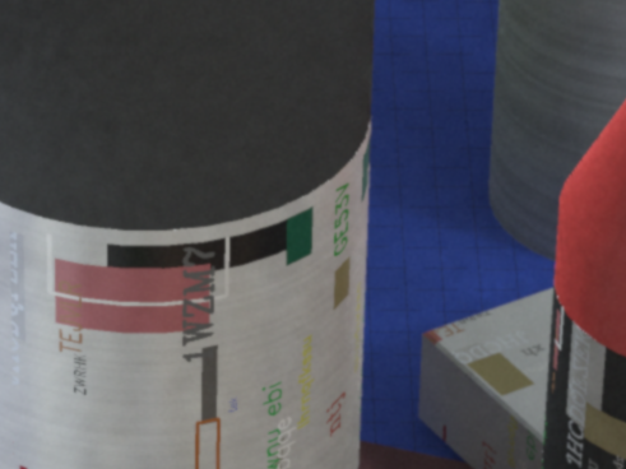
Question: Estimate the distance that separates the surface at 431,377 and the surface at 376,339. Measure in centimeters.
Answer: 4.4

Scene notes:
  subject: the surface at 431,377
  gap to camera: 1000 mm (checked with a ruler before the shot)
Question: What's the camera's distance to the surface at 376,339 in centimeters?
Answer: 104.1

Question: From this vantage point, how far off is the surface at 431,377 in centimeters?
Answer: 100

